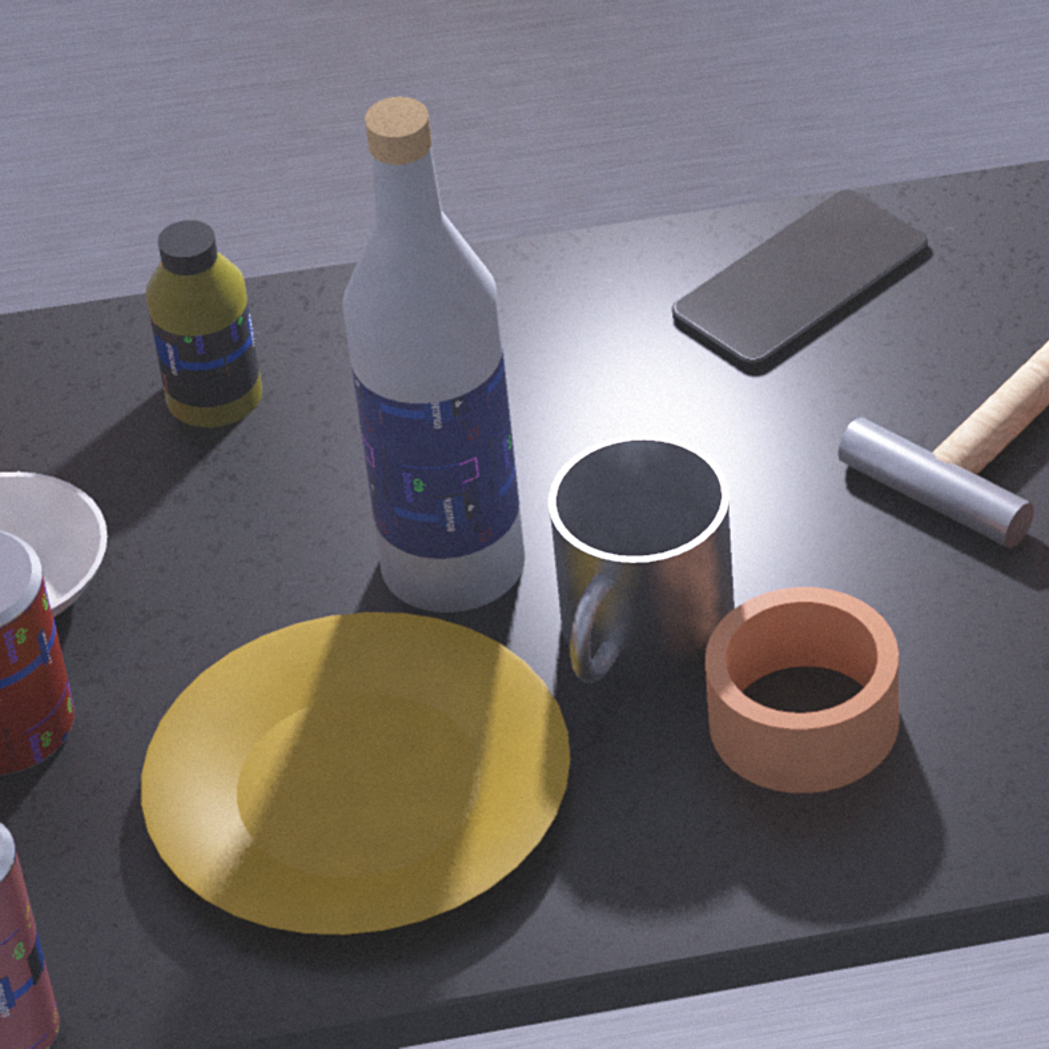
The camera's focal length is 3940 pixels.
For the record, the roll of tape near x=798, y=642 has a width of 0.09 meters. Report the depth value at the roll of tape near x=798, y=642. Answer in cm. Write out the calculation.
Real span = 9.0 cm, as given
Endpoints: (707, 690), (897, 690)
Span in pixels = 897 - 707 = 190 px
Distance from the camera = focal length * real span / span in pixels = 3940 * 9.0 / 190 = 186.6 cm
